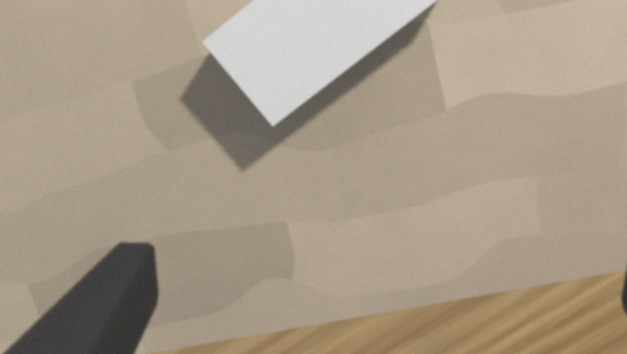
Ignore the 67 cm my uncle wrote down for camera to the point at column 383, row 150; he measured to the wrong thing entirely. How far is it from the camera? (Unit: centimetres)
about 27.3 centimetres

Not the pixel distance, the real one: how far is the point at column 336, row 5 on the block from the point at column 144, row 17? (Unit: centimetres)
about 8.4 centimetres

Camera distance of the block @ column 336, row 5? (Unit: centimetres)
about 22.1 centimetres

